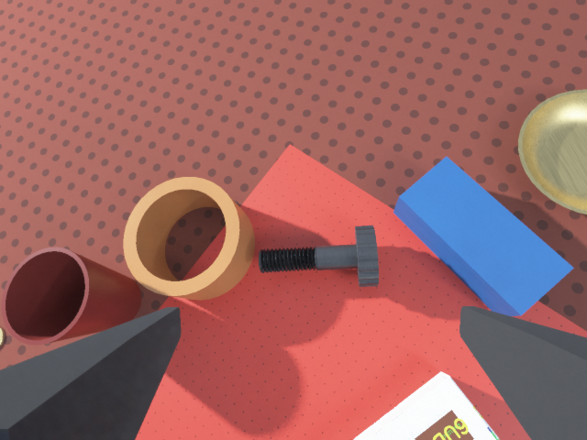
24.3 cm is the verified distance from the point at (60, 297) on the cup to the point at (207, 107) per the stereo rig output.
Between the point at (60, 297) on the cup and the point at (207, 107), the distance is 24.3 cm.
